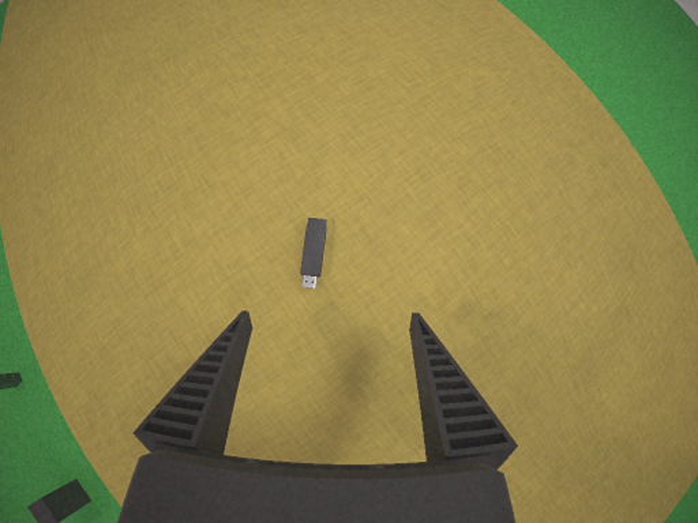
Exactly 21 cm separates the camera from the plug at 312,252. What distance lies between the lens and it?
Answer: 21 cm
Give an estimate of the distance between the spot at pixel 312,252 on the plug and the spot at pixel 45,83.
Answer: about 40.4 cm
